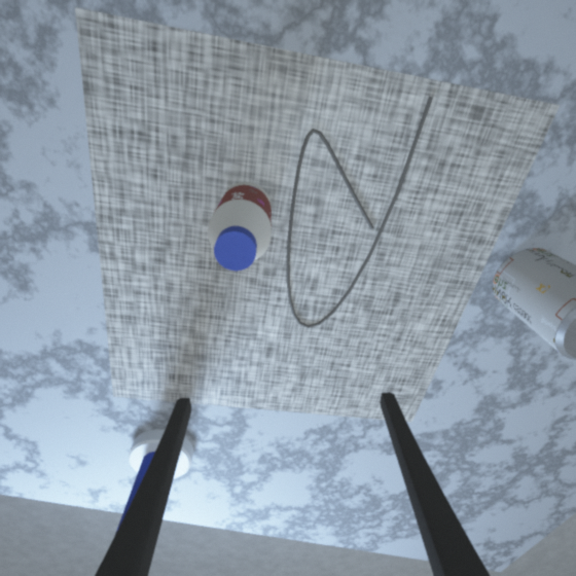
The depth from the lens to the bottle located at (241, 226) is 10 in.
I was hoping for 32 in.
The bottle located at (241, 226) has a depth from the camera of 10 in.
